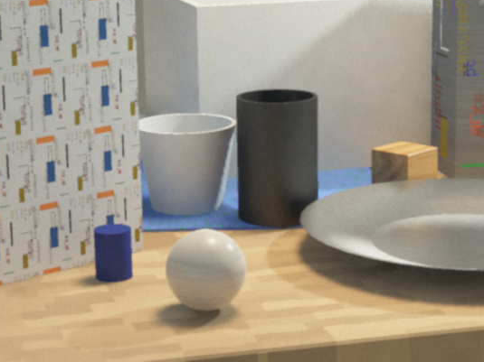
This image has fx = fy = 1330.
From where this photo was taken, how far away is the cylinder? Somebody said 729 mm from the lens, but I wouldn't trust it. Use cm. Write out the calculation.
Real size ≈ 4.4 cm
Opposite edges: (112, 224), (114, 281)
Apparent size = √((114 - 112)² + (281 - 224)²) = 57 px
Depth = focal length × real size / apparent size = 1330 × 4.4 / 57 = 102.7 cm
